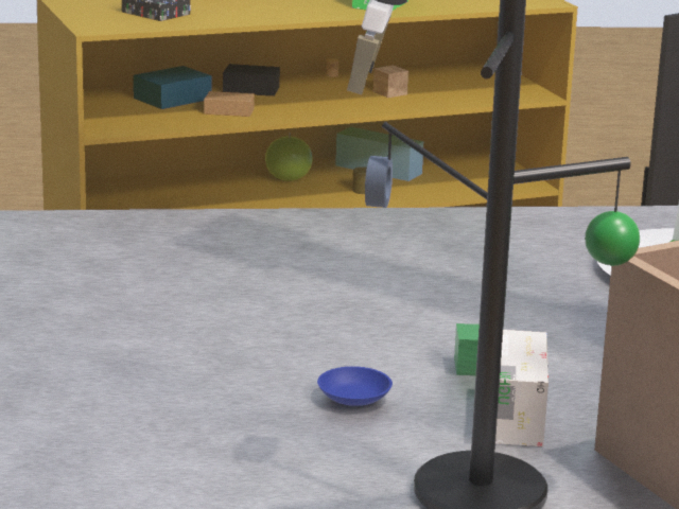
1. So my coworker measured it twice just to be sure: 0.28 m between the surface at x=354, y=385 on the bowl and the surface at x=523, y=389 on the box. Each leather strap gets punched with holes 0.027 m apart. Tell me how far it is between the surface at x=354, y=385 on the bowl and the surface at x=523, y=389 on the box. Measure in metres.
Straight line: 0.28 m.
